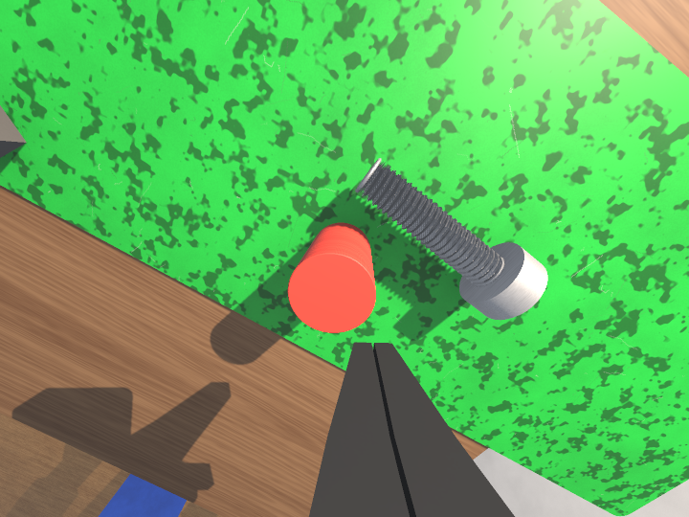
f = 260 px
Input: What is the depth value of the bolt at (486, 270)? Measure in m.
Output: 0.128 m.
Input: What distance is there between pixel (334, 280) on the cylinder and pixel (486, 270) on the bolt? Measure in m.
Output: 0.078 m.
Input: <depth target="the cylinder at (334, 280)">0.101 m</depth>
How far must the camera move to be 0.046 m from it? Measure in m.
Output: 0.055 m.
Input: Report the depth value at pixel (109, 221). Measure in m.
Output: 0.161 m.
